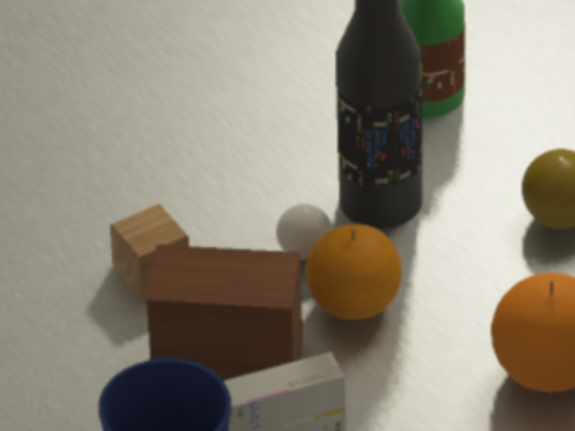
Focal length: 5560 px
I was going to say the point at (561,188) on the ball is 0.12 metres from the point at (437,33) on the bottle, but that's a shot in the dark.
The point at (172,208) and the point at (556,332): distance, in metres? roughly 0.34 metres
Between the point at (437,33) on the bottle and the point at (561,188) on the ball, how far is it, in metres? roughly 0.16 metres
